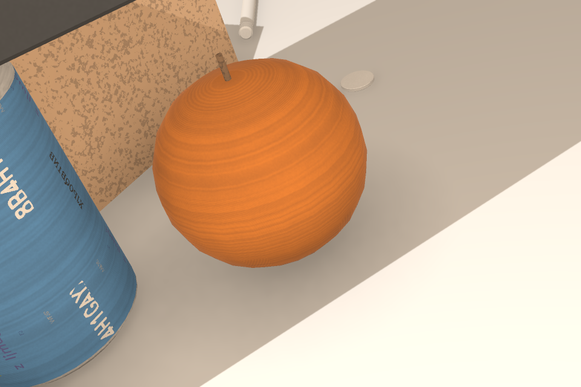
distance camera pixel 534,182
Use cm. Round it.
Relative to the camera, pixel 534,182 sits at a depth of 28 centimetres.
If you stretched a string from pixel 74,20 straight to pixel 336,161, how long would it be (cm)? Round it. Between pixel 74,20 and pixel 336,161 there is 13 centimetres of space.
From pixel 74,20 to pixel 336,161 it is 13 centimetres.
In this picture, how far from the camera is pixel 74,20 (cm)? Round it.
Pixel 74,20 is at a depth of 13 centimetres.
